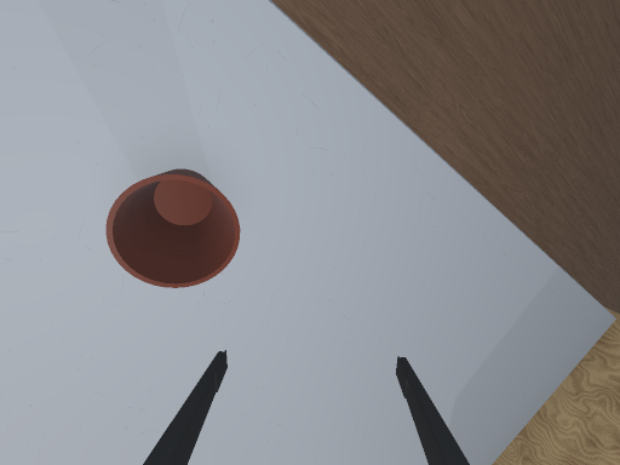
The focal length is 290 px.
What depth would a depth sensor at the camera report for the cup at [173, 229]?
0.228 m
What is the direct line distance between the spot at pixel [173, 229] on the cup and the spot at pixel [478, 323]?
0.449 m
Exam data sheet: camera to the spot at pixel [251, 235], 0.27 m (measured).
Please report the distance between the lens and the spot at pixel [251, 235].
0.27 m
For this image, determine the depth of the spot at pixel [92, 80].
0.192 m
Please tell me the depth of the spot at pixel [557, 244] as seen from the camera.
1.904 m
